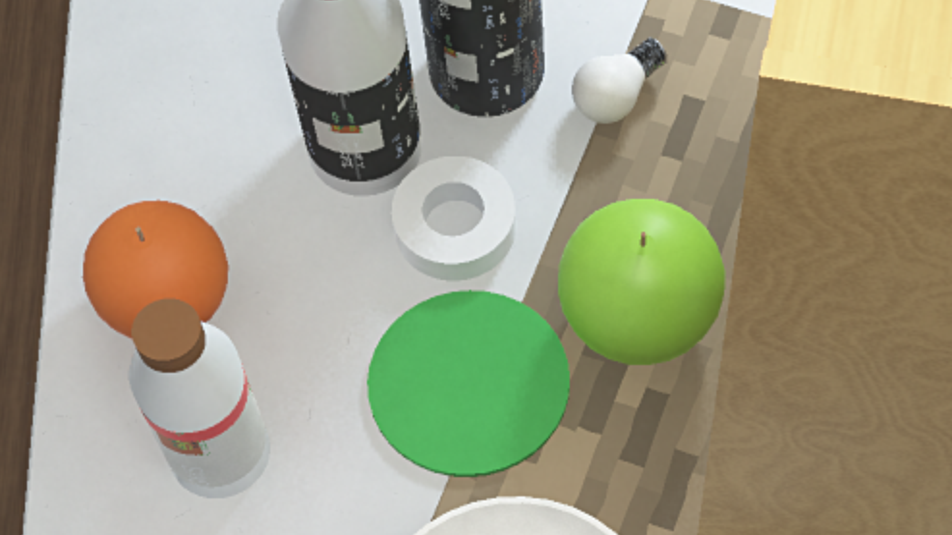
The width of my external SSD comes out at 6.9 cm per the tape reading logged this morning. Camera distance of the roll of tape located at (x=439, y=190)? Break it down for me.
Actual span ≈ 6.2 cm
Endpoints: (392, 218), (514, 218)
Span in the image = 514 - 392 = 122 px
Focal length ≈ 1990 px
Depth = focal length · actual span / span in the image = 1990 · 6.2 / 122 = 101.1 cm
